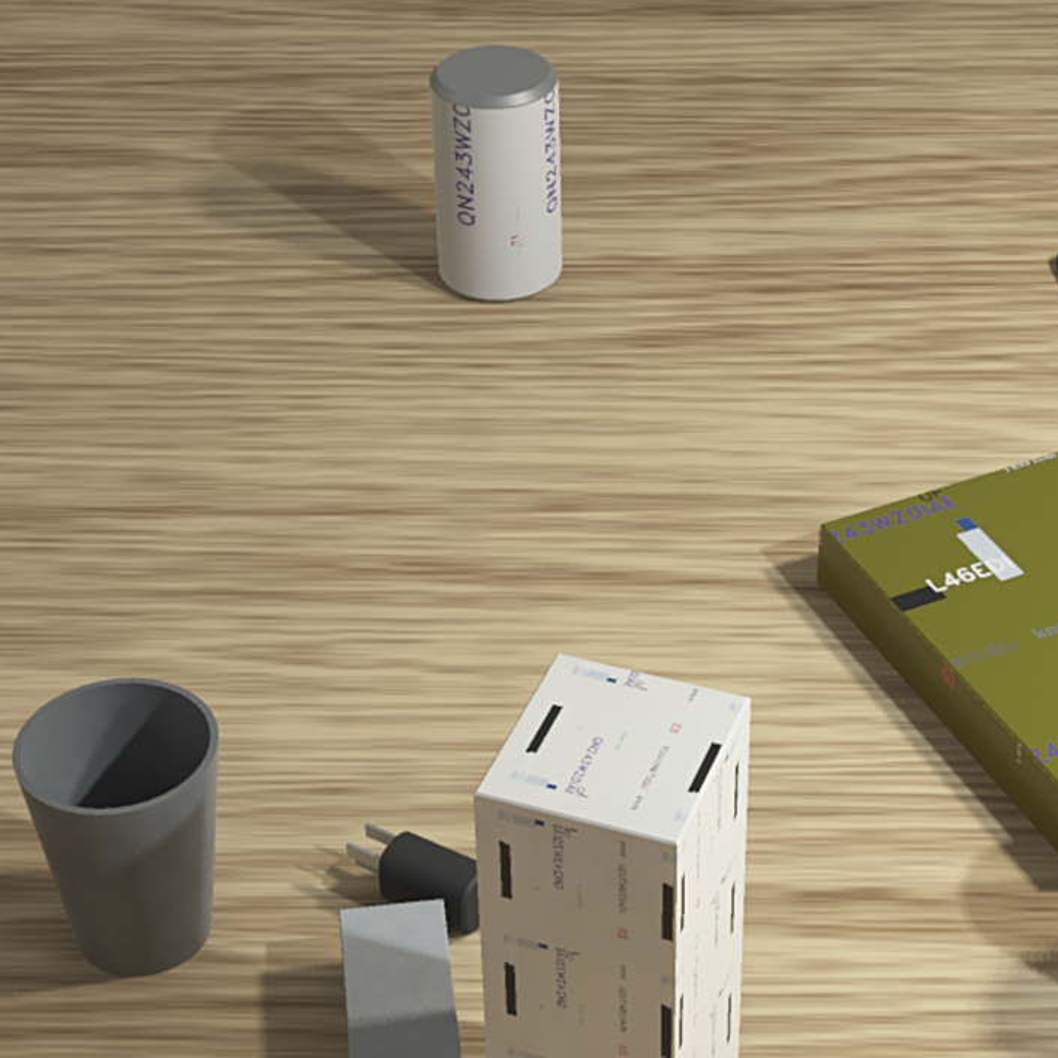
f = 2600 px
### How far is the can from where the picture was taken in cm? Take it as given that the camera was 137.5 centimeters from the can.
137.5 centimeters

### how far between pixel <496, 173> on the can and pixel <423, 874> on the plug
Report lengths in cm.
approximately 46.9 centimeters

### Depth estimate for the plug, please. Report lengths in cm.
approximately 103.3 centimeters

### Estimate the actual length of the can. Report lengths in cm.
approximately 13.8 centimeters

